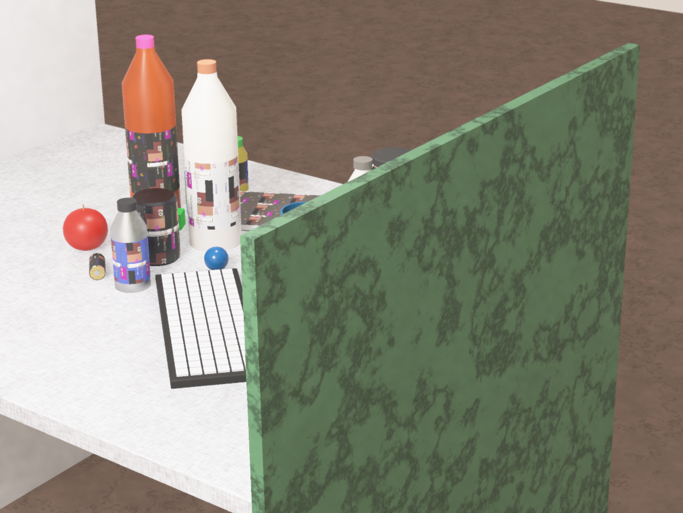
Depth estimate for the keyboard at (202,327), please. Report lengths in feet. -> It's roughly 7.1 feet from the lens.
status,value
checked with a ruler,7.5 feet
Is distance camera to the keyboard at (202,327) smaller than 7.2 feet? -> no
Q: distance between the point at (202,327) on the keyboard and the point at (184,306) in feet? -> 0.3 feet
